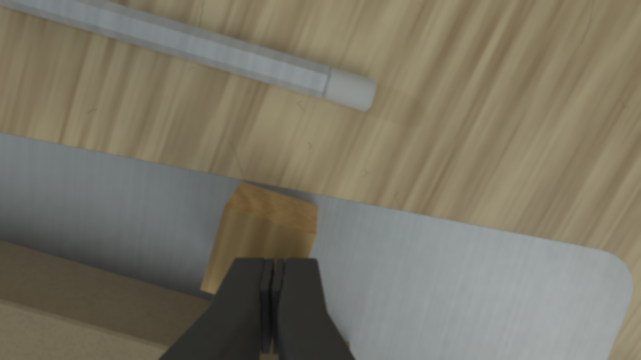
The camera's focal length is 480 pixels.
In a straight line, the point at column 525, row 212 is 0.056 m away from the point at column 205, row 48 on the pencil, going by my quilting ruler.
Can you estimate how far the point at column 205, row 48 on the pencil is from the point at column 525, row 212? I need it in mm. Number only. 56
